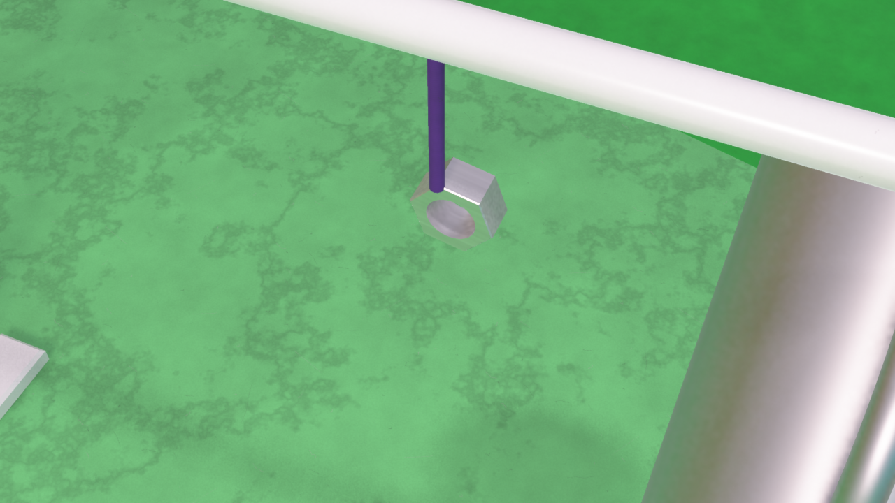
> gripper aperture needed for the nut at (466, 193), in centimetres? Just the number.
2.1
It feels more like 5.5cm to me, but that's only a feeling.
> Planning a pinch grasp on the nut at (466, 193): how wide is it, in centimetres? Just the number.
2.1
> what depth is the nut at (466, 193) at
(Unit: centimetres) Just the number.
27
